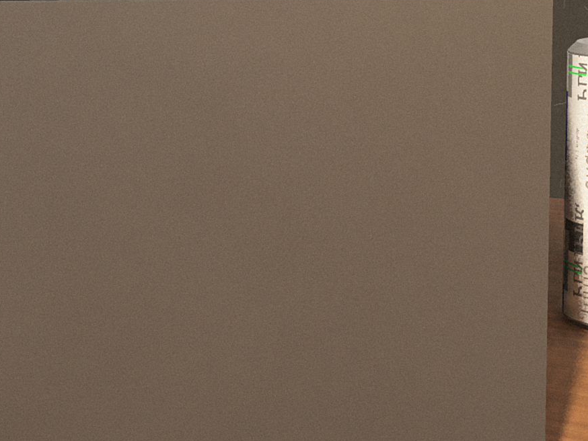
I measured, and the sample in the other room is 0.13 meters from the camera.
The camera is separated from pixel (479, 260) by 0.45 meters.
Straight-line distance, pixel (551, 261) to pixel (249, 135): 0.36 meters.
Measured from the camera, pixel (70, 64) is 0.46 meters away.
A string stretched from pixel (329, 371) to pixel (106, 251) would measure 0.09 meters.
